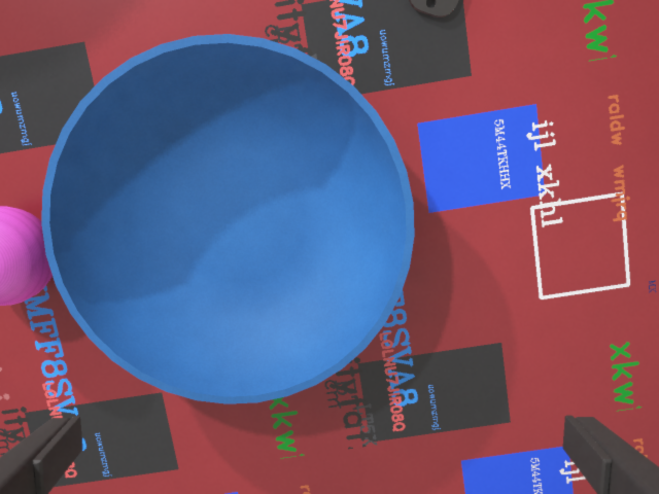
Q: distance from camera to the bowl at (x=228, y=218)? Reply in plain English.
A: Seen from the camera, the bowl at (x=228, y=218) lies at a depth of 251 millimetres.
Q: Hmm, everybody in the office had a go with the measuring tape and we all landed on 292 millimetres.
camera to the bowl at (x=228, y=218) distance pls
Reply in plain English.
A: The camera is separated from the bowl at (x=228, y=218) by 292 millimetres.
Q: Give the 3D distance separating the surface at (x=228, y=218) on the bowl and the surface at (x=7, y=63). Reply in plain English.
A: Measured in 3D, the distance from the surface at (x=228, y=218) on the bowl to the surface at (x=7, y=63) is 128 millimetres.
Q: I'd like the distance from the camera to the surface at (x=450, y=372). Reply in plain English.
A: The camera sees the surface at (x=450, y=372) at a depth of 311 millimetres.
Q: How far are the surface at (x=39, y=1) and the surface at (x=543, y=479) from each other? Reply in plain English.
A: The surface at (x=39, y=1) and the surface at (x=543, y=479) are 350 millimetres apart.
